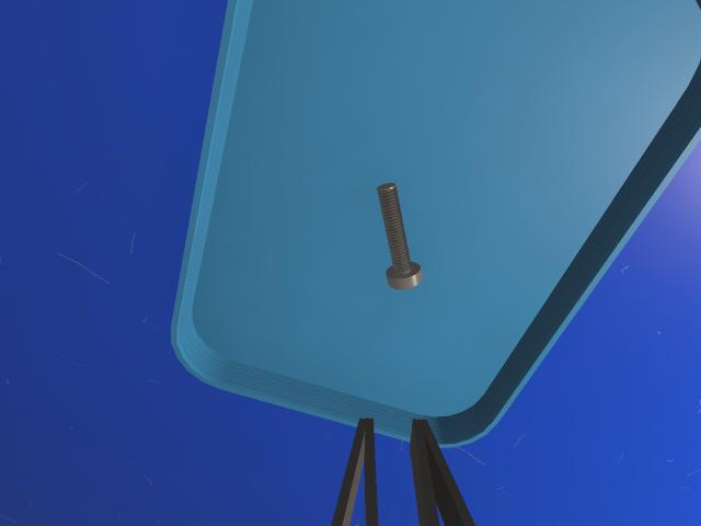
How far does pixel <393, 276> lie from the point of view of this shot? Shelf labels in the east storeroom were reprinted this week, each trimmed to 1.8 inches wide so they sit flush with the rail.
8.6 inches

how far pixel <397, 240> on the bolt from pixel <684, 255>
6.3 inches

